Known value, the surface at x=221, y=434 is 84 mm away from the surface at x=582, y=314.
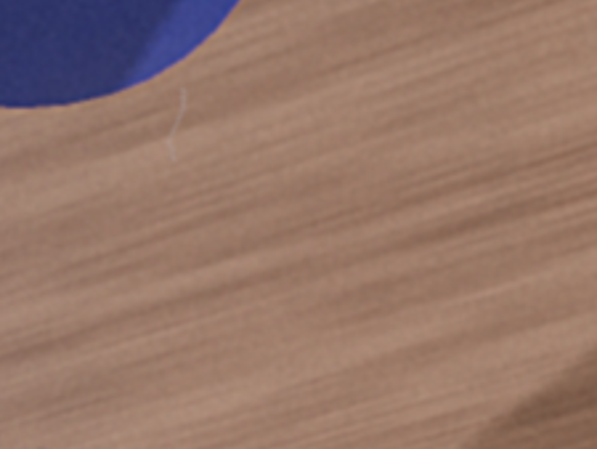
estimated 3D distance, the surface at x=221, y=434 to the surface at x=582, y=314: 84 mm.
